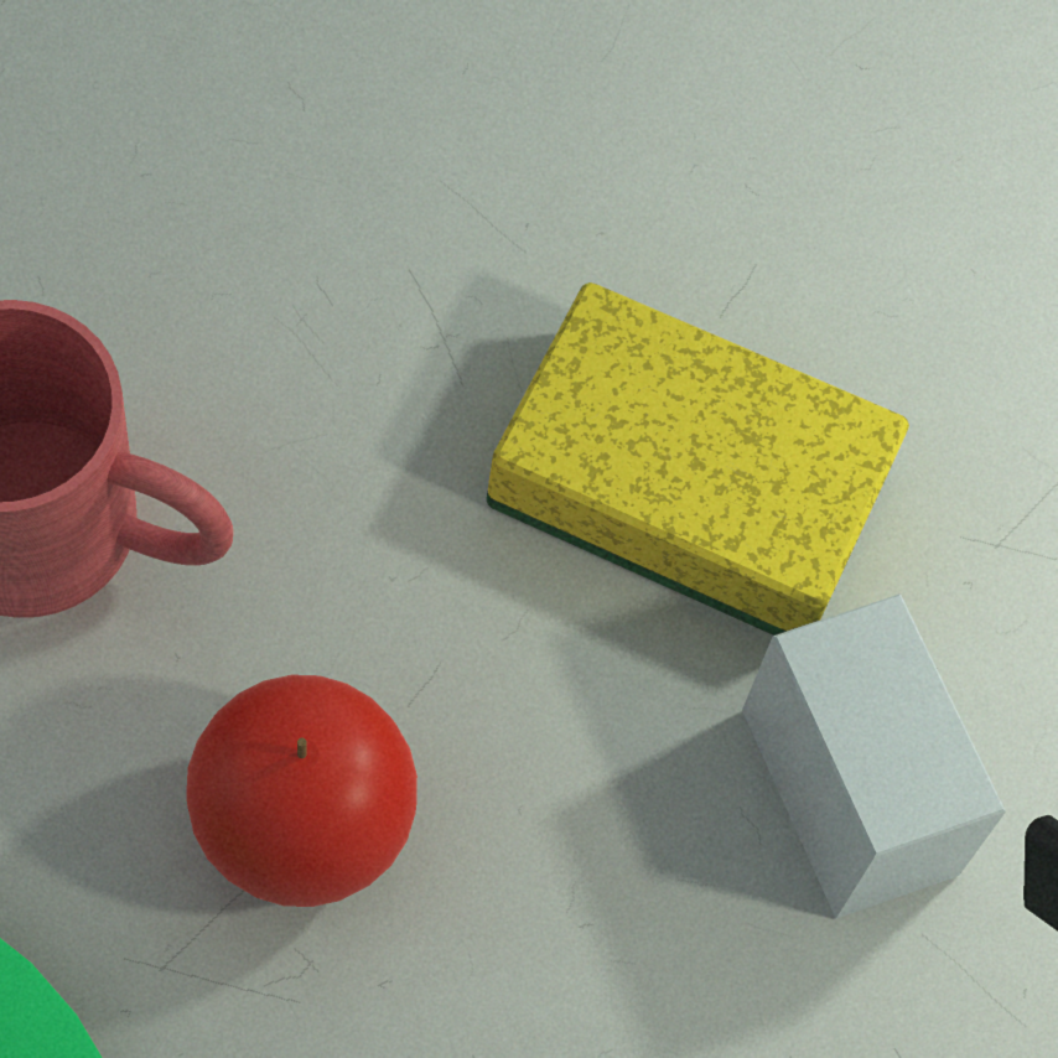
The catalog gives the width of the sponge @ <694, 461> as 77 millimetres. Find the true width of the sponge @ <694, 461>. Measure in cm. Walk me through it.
Real size = 7.7 cm (from the question)
So the width is 7.7 cm.
